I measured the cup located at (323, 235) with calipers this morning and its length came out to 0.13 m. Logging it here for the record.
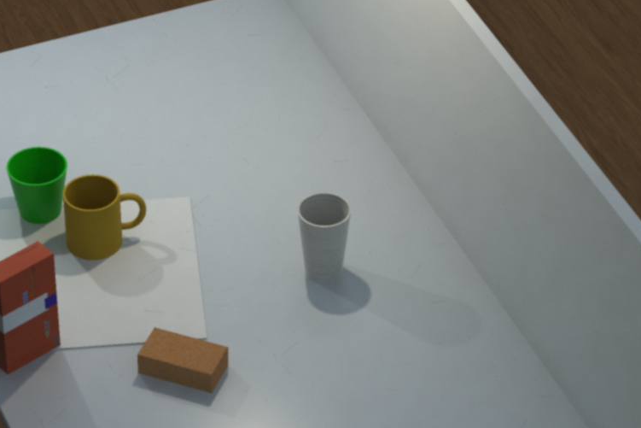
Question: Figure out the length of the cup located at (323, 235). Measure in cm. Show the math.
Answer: Actual size = 13.0 cm (your figure)
No estimate is needed, so the answer is 13.0 cm.
